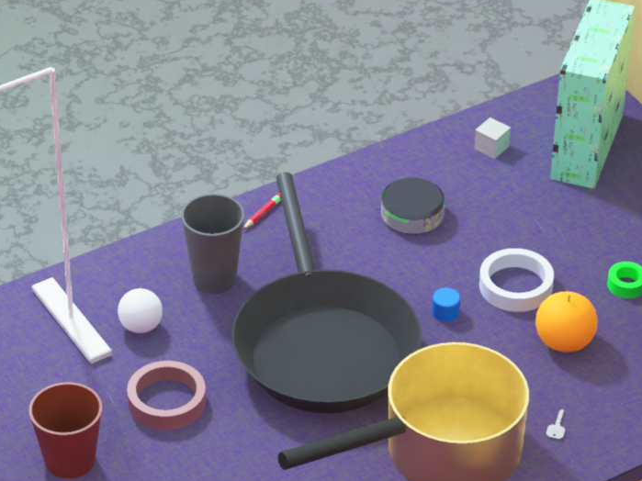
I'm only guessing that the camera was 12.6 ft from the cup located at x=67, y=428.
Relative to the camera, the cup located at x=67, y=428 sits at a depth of 10.4 ft.
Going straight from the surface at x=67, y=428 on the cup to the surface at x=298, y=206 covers 1.5 ft.
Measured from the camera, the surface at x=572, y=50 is 11.3 ft away.
